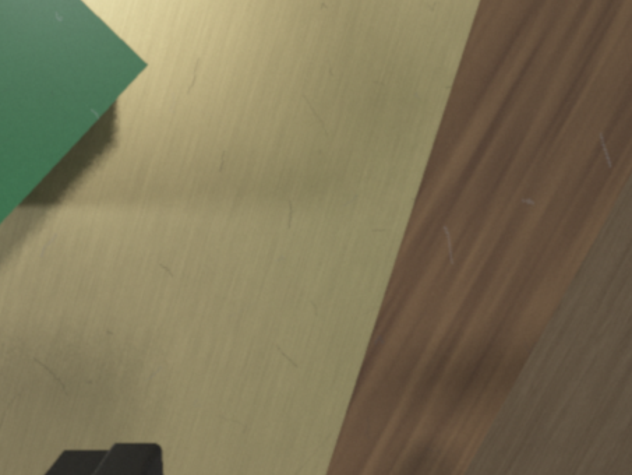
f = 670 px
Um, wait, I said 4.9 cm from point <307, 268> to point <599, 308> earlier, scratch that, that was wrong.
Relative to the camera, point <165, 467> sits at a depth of 14.8 cm.
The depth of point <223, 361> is 15 cm.
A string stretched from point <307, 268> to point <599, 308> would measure 113.3 cm.
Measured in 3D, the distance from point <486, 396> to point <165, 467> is 8.8 cm.
